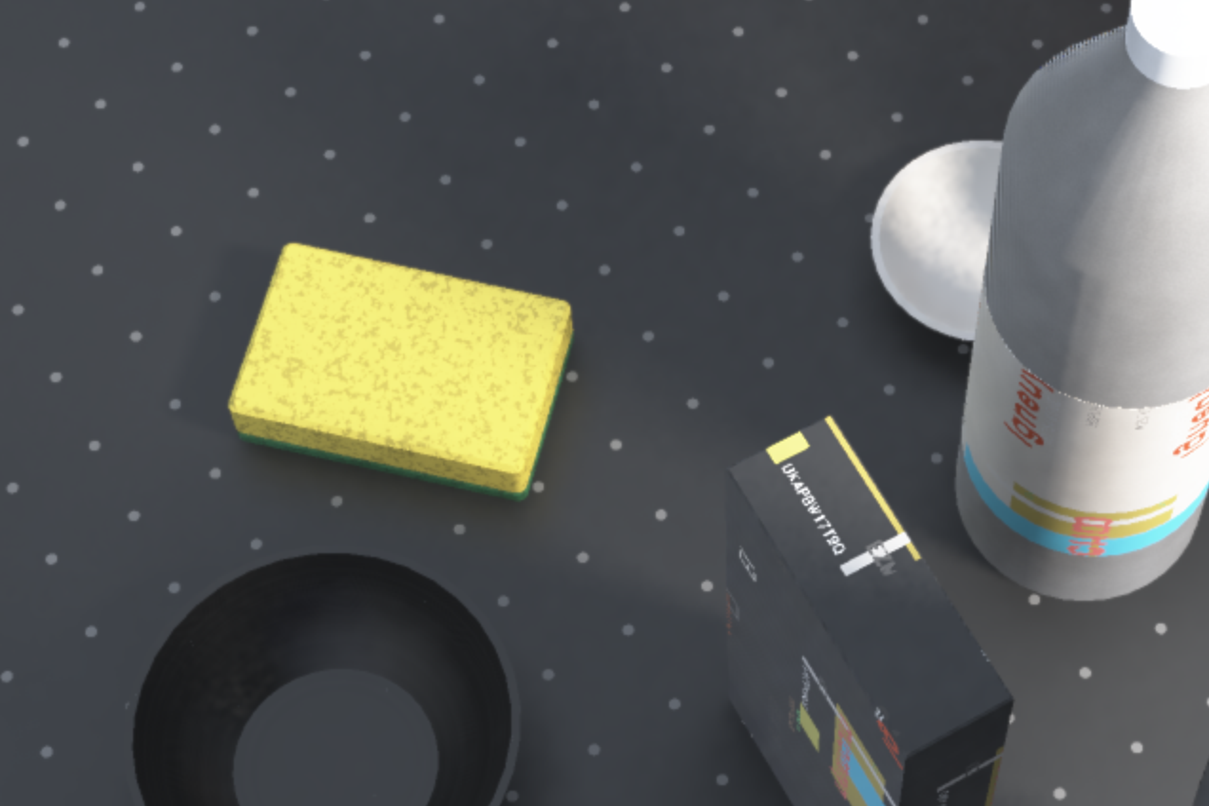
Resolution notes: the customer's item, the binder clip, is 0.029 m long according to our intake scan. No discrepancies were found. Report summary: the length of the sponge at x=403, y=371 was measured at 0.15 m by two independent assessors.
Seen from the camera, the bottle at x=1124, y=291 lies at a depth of 1.223 m.
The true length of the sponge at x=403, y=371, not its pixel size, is 0.15 m.
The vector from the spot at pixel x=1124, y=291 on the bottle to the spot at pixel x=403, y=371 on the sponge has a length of 0.428 m.
